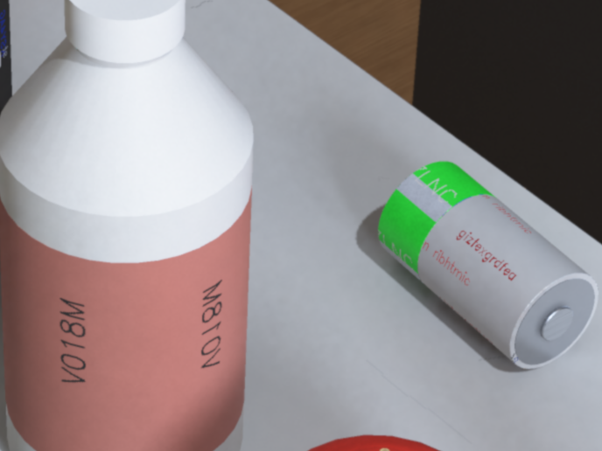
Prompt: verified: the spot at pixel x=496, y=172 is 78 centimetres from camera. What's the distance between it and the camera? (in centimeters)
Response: 78 cm

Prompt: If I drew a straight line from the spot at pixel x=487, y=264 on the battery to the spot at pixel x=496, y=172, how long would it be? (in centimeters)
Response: 6.9 cm

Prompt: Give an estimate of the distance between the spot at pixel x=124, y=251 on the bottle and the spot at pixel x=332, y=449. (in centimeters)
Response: 6.1 cm

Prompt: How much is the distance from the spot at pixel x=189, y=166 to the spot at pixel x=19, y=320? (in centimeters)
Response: 6 cm

